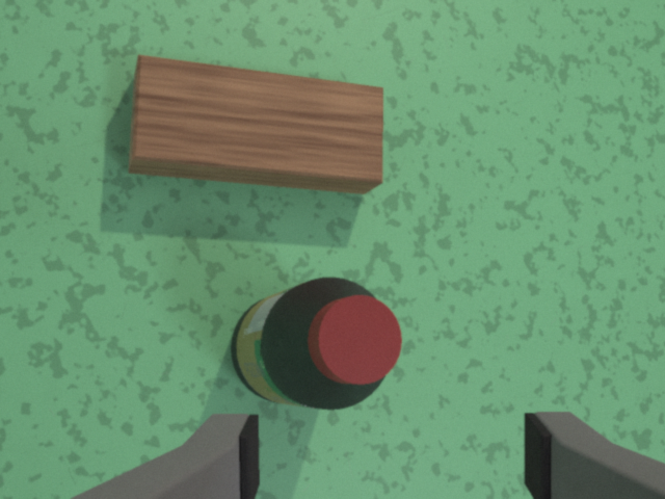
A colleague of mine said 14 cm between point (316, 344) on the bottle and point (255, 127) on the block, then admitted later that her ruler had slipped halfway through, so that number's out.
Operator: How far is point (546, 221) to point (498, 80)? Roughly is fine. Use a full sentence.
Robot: The segment joining point (546, 221) and point (498, 80) has a length of 8 cm.
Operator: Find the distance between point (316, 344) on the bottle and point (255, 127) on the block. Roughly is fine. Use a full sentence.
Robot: Taking depth into account, point (316, 344) on the bottle and point (255, 127) on the block are 12 cm apart.
